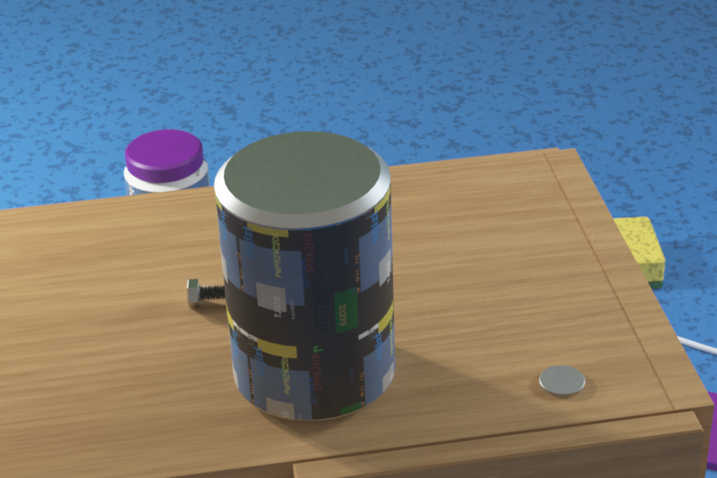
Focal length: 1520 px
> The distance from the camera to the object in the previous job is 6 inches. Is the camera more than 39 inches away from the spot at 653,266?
Yes
